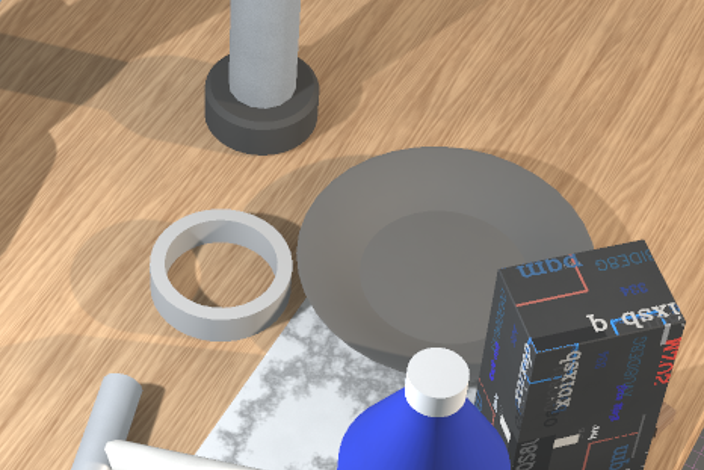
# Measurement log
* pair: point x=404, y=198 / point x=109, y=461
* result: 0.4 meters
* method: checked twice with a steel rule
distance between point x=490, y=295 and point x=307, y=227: 0.2 meters
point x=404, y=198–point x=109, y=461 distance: 0.4 meters
